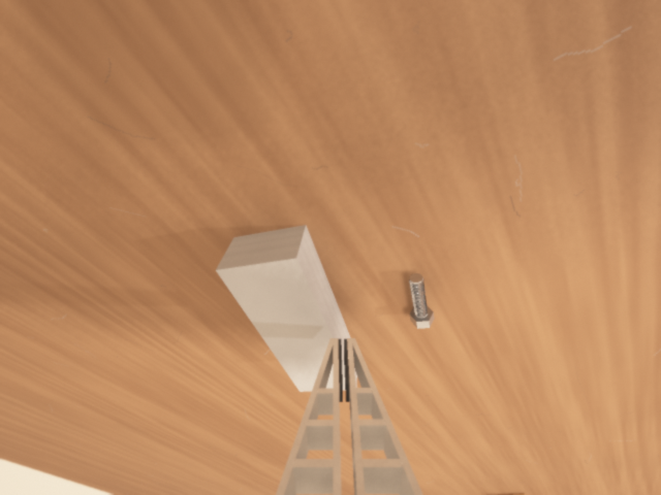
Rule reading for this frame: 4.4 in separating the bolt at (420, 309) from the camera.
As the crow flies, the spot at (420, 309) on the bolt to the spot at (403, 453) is 2.1 in.
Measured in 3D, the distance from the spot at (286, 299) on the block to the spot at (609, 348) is 5.2 in.
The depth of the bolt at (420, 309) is 4.4 in.
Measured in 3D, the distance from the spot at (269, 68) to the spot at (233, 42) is 0.4 in.
